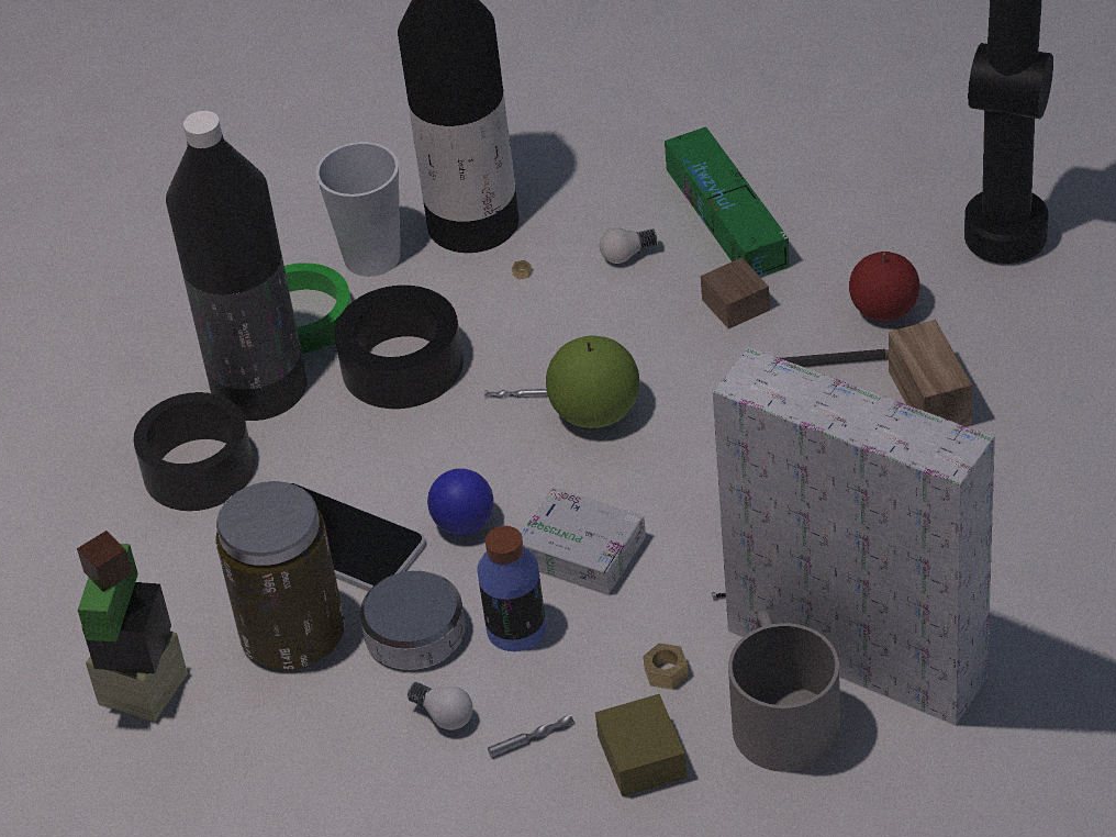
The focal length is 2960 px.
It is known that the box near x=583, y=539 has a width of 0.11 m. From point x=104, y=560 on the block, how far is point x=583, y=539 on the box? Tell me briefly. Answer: 0.49 m
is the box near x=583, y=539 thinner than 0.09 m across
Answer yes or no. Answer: no
